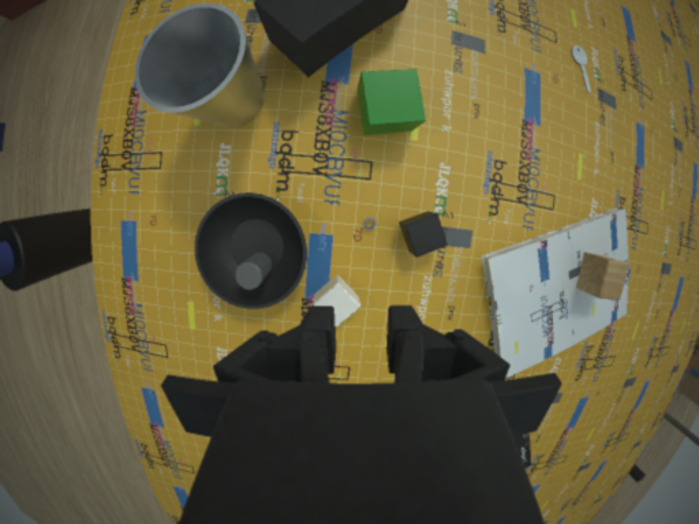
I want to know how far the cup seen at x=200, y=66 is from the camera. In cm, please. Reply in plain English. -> The cup seen at x=200, y=66 is at a depth of 18.5 centimeters.
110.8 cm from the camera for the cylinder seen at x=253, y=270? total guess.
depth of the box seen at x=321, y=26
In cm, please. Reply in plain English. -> The range from the camera to the box seen at x=321, y=26 is 16.4 centimeters.
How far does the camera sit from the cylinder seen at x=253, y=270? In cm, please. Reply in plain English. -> The cylinder seen at x=253, y=270 has a depth from the camera of 21.7 centimeters.
